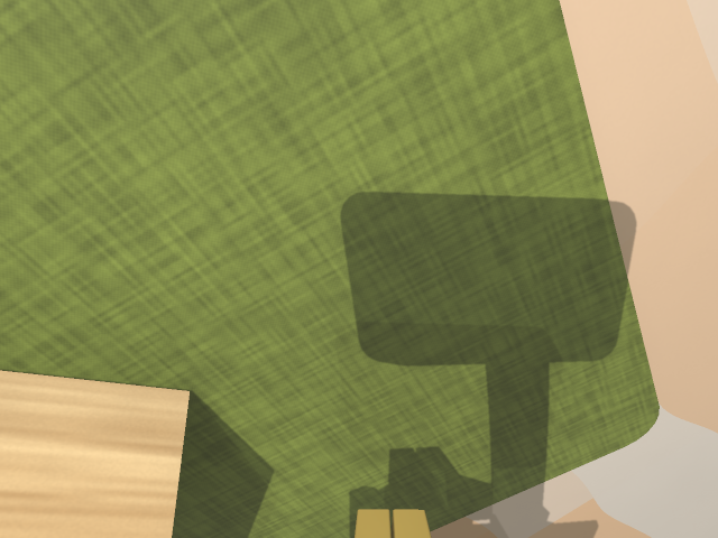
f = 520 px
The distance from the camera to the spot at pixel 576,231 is 12.1 centimetres.
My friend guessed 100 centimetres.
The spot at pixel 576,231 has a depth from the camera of 12.1 centimetres.
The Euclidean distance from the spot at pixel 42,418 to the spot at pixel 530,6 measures 12.4 centimetres.
